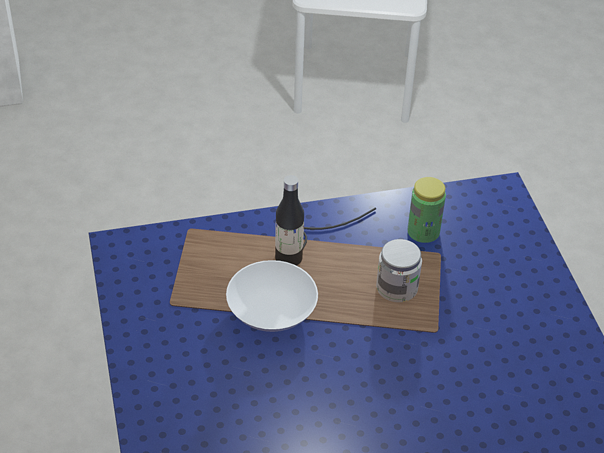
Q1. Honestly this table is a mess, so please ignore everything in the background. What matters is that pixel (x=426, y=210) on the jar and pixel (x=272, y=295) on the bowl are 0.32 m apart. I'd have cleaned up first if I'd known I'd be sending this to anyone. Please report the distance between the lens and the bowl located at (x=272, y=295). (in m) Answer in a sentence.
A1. The camera is separated from the bowl located at (x=272, y=295) by 2.1 m.

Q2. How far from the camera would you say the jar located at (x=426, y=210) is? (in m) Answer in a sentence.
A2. The depth of the jar located at (x=426, y=210) is 2.15 m.

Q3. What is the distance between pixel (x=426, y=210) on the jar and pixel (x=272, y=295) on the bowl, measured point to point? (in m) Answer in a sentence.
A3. Measured point to point, pixel (x=426, y=210) on the jar and pixel (x=272, y=295) on the bowl are 0.32 m apart.

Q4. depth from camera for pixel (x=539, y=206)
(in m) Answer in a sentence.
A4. The range from the camera to pixel (x=539, y=206) is 3.26 m.

